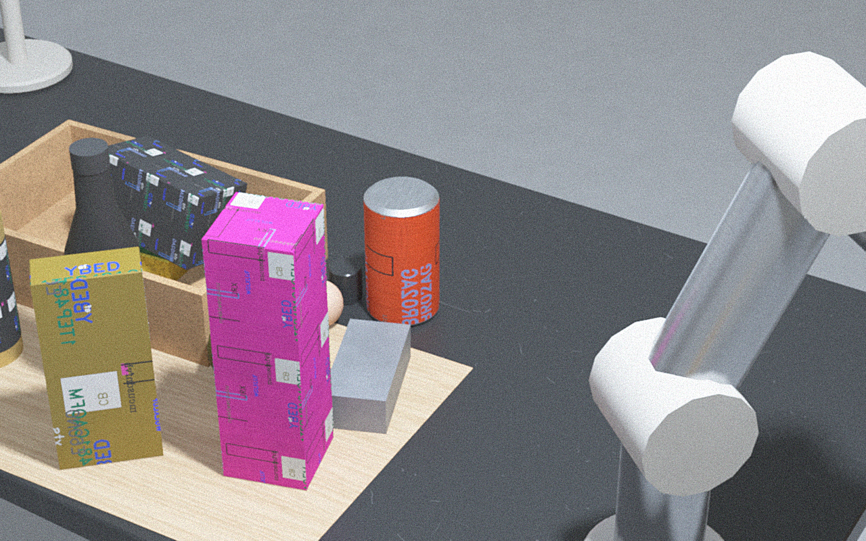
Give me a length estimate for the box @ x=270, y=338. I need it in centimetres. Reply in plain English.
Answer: The span of the box @ x=270, y=338 along its longest direction is 23 centimeters.
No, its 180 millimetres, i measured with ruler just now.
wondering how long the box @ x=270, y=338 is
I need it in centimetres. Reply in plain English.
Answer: Along its longest axis, the box @ x=270, y=338 measures 18 centimeters.
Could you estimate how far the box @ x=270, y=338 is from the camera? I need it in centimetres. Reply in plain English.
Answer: The depth of the box @ x=270, y=338 is 95 centimeters.
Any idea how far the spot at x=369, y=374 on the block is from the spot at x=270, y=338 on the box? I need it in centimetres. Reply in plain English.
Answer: The vector from the spot at x=369, y=374 on the block to the spot at x=270, y=338 on the box has a length of 13 centimeters.
